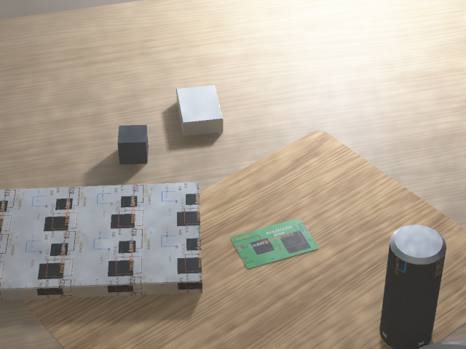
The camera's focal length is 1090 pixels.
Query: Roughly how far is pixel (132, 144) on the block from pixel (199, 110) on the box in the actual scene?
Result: around 11.1 cm
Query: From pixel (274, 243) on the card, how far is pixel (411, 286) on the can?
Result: around 22.6 cm
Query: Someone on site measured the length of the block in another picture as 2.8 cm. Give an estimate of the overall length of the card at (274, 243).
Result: around 8.4 cm
